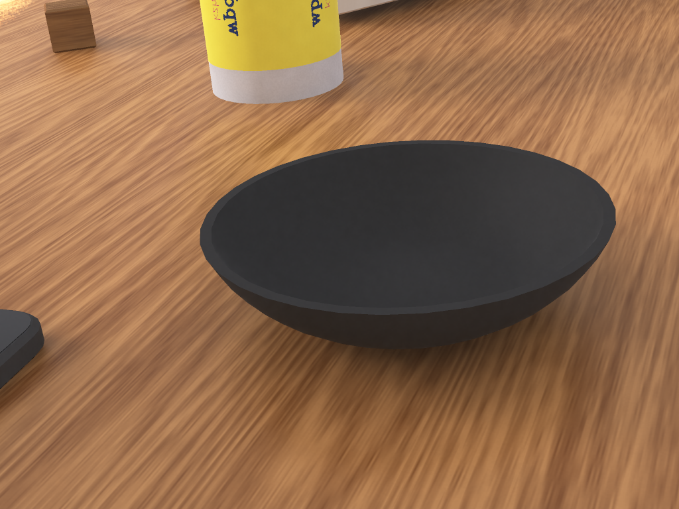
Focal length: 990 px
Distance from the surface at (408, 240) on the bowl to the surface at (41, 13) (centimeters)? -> 44.9
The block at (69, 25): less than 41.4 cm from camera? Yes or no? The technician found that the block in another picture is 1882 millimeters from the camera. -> No
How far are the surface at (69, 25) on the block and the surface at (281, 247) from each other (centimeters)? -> 32.1
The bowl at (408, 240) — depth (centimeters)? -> 29.2
